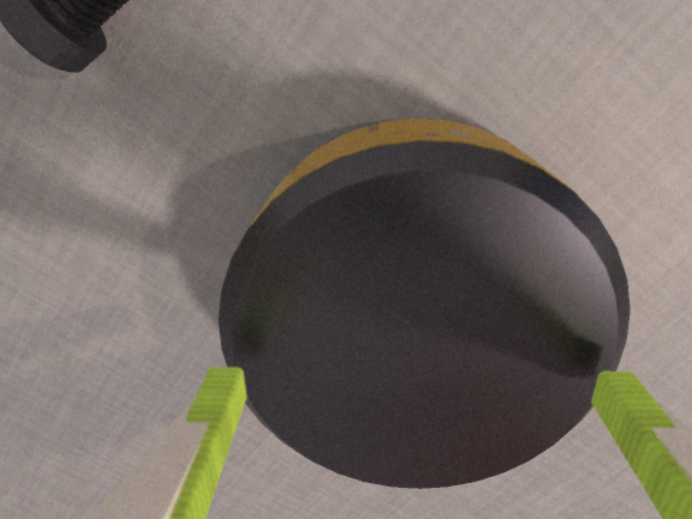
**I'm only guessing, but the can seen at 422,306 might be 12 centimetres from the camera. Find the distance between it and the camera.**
About 9 centimetres

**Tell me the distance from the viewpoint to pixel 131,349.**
About 14.2 centimetres

